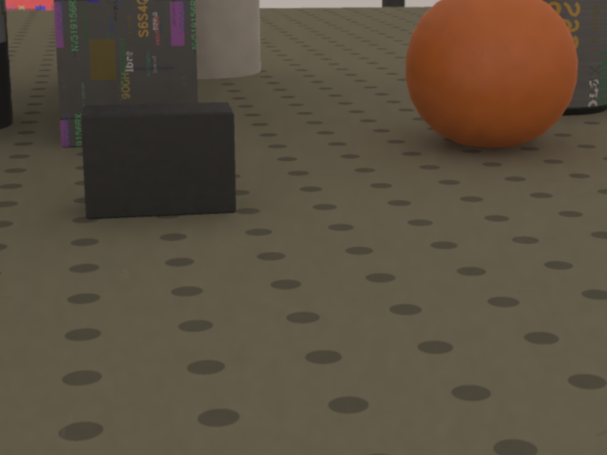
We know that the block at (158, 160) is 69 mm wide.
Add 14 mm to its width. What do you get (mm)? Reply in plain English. That comes to 83 mm.
